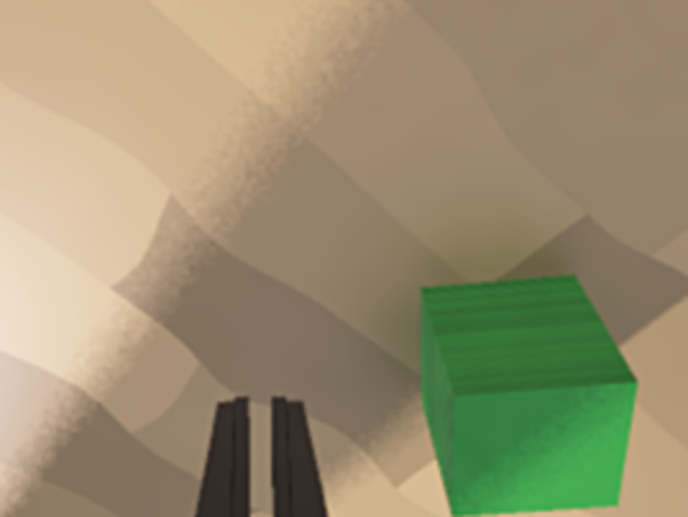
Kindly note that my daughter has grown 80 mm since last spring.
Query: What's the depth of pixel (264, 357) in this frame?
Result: Approx. 183 mm.
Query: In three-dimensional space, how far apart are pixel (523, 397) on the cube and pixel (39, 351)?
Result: Approx. 98 mm.
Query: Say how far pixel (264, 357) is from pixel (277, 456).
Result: Approx. 71 mm.
